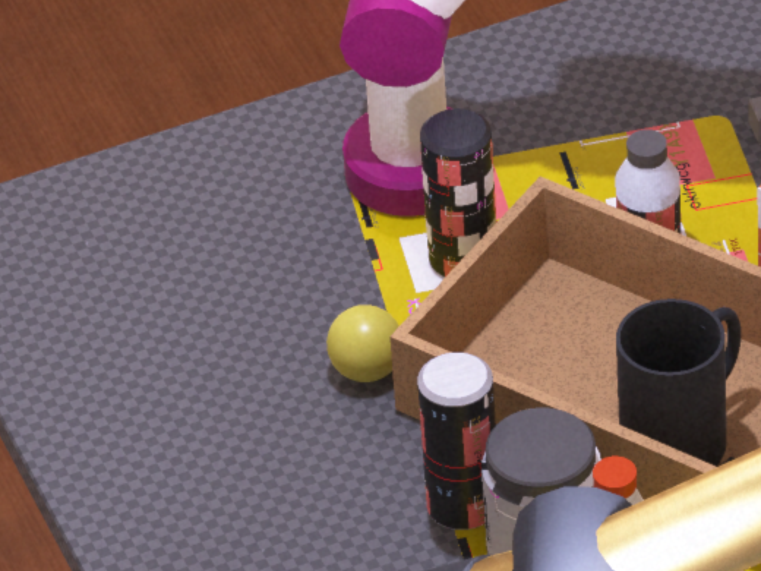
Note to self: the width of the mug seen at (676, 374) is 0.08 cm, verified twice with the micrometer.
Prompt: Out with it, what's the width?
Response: I think there's been a mix-up: it looks like 0.08 meters, not 0.08 cm.

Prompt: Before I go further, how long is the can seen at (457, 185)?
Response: I'd put the can seen at (457, 185) at 0.12 meters.

